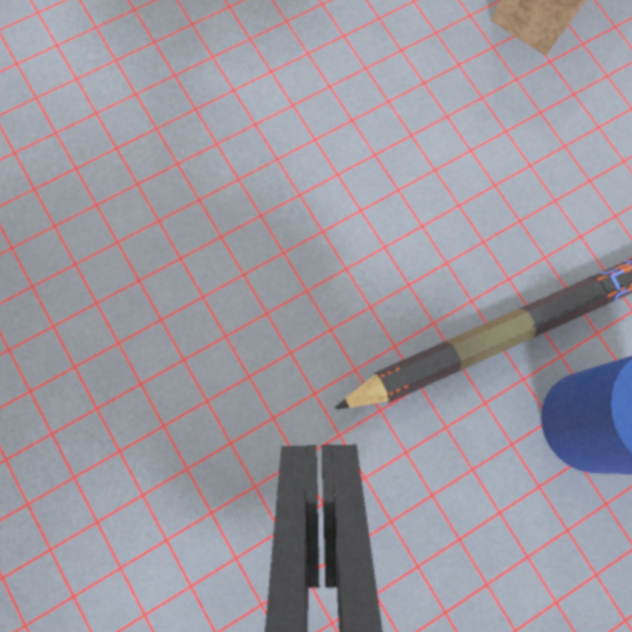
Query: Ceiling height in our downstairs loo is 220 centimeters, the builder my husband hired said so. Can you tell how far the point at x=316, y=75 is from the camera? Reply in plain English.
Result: It's 20.4 centimeters away.
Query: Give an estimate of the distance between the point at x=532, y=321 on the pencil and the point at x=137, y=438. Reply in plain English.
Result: About 12.3 centimeters, straight-line.
